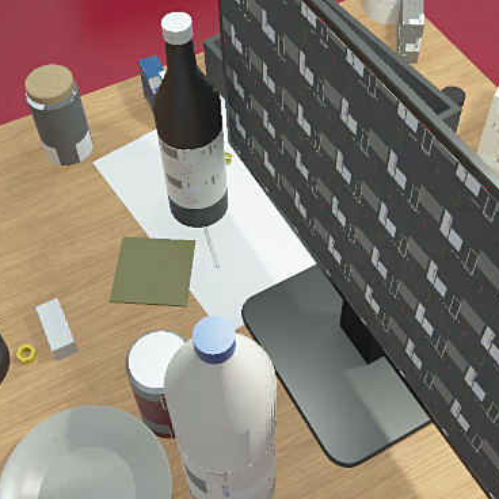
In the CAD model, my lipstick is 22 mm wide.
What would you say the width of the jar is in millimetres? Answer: 62
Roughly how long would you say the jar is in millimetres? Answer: 140
